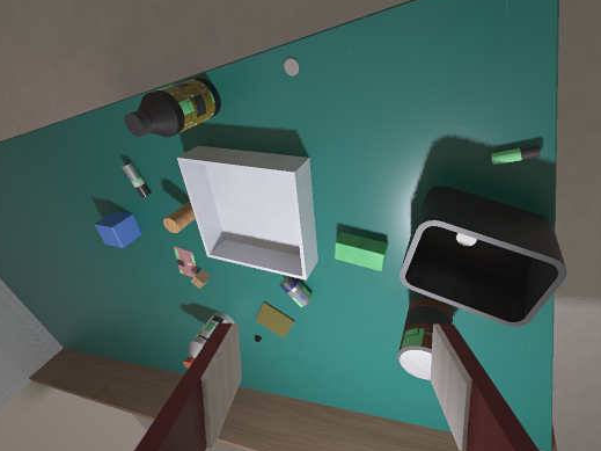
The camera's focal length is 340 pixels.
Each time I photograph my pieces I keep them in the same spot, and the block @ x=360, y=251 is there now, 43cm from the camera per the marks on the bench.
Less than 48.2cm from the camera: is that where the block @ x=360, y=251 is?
yes

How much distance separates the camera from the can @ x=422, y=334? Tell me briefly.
The distance from the camera to the can @ x=422, y=334 is 40.5cm.

